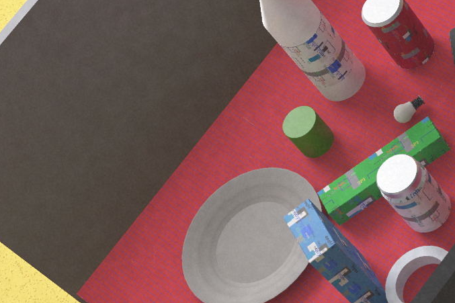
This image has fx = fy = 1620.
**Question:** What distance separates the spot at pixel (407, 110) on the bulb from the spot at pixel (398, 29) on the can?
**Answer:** 12 cm

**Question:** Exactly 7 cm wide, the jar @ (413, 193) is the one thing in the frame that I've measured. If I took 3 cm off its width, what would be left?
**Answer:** 4 cm

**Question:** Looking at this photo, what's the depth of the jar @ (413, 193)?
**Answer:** 229 cm

